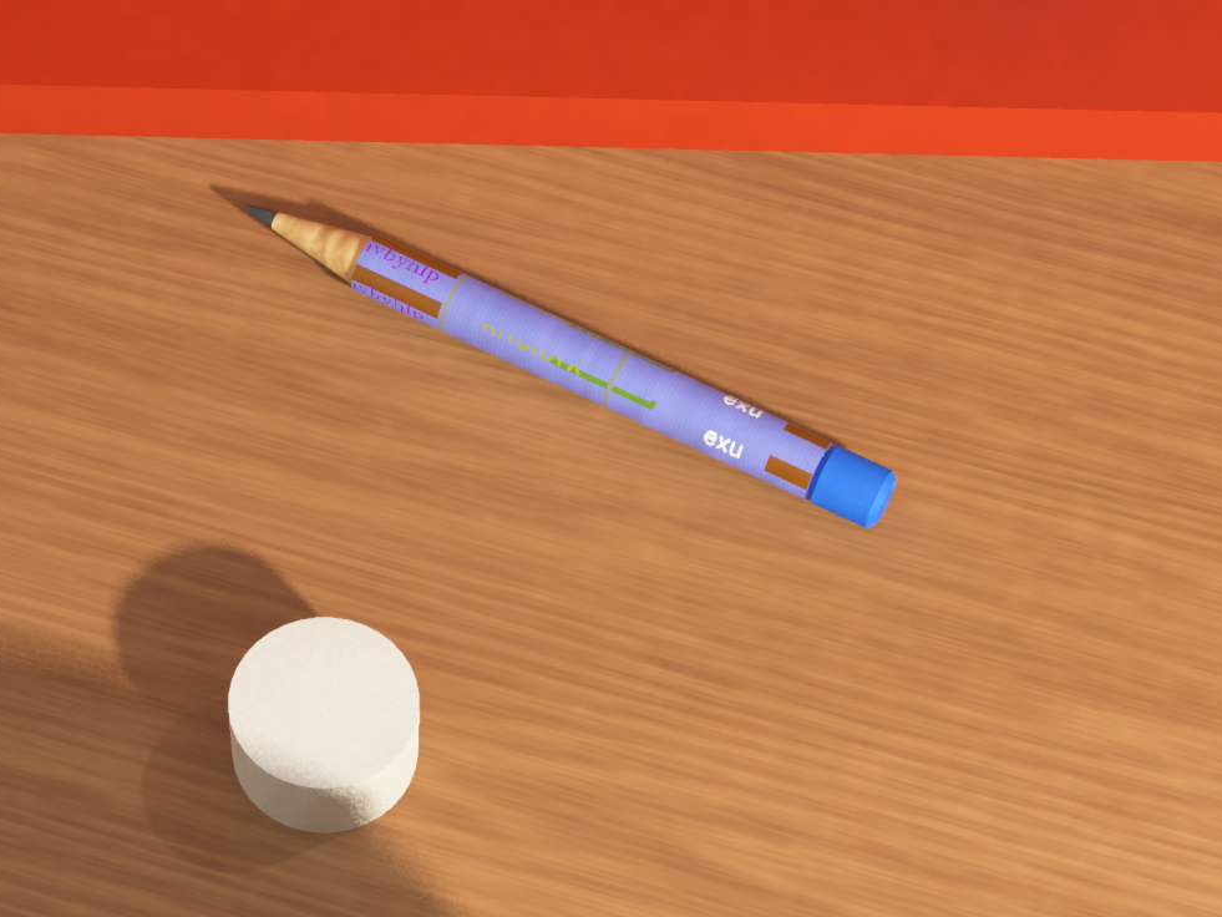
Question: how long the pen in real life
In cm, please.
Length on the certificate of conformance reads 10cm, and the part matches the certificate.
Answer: 10

